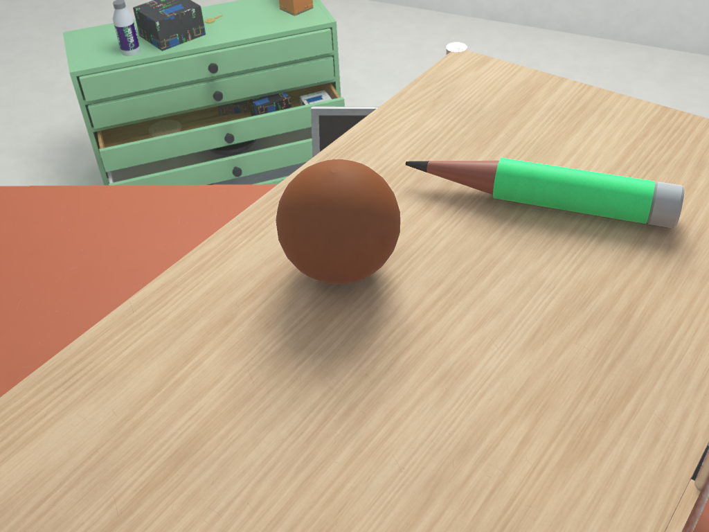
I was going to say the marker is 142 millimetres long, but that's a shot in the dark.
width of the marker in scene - 15 millimetres
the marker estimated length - 105 millimetres
